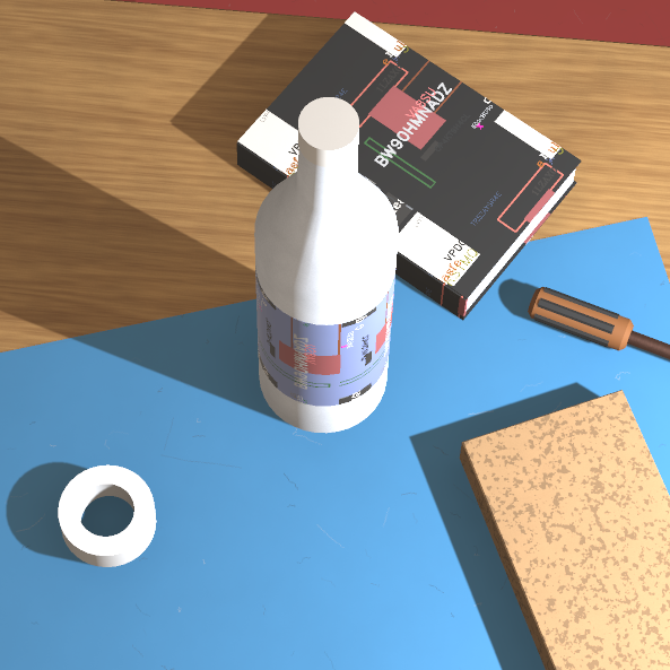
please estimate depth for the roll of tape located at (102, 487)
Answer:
1.45 m
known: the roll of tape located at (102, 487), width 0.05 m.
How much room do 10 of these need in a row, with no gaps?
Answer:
0.5 m
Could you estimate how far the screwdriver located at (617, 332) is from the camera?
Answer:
1.36 m
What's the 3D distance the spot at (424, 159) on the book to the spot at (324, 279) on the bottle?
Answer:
0.22 m
